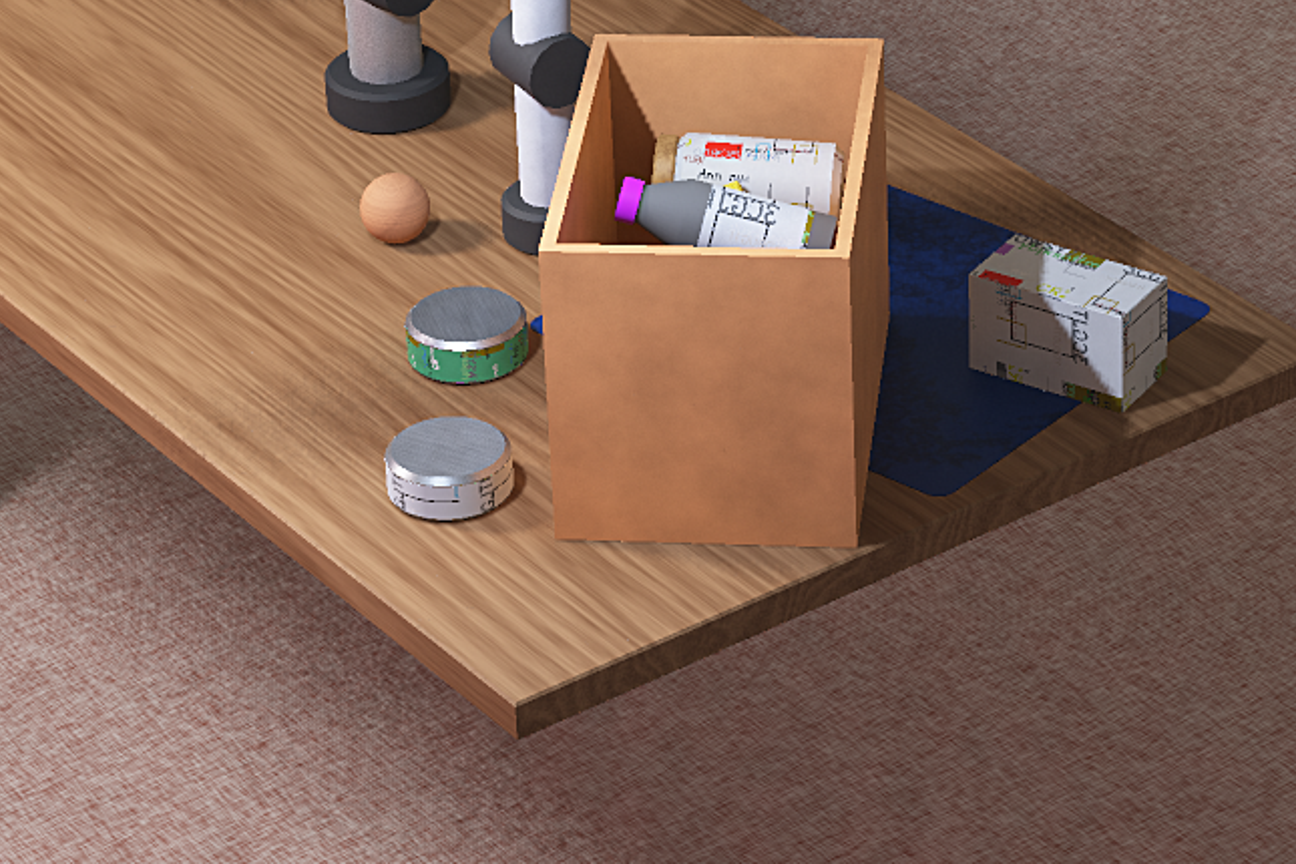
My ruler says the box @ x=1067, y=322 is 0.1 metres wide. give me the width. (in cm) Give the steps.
Real size ≈ 10.0 cm (given)
Answer: 10.0 cm
